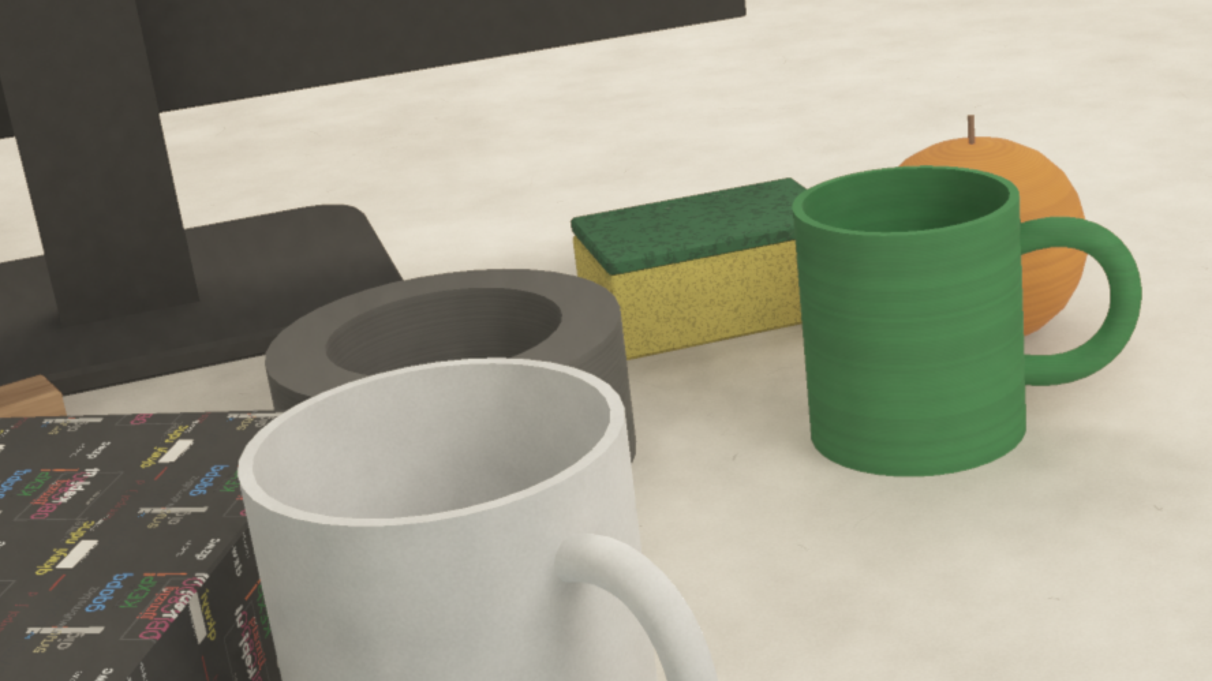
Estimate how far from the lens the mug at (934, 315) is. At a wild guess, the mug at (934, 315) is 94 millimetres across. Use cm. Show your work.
Physical size ≈ 10.4 cm
Edge pixels: (803, 330), (1139, 303)
Size in the image = √((1139 − 803)² + (330 − 303)²) = 337 px
Focal length ≈ 1730 px
Depth = focal length × physical size ÷ size in the image = 1730 × 10.4 ÷ 337 = 53.4 cm
